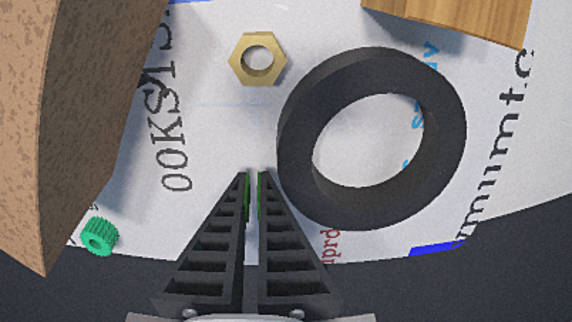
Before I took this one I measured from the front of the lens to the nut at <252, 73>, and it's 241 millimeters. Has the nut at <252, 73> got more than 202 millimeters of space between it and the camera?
yes
